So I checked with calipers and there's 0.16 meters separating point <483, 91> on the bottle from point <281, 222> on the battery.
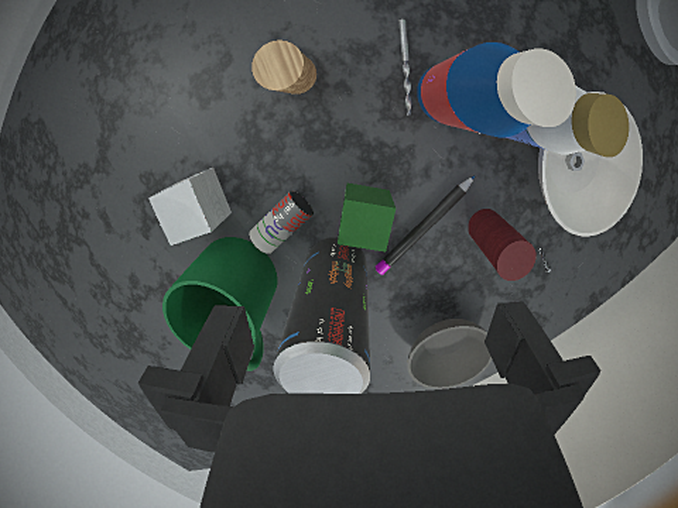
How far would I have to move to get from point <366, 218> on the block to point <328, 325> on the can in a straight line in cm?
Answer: 7.7 cm
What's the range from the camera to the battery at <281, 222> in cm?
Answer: 21.9 cm
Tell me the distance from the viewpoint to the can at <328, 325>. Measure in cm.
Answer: 15 cm
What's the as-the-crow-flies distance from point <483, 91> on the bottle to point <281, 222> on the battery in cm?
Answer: 16 cm
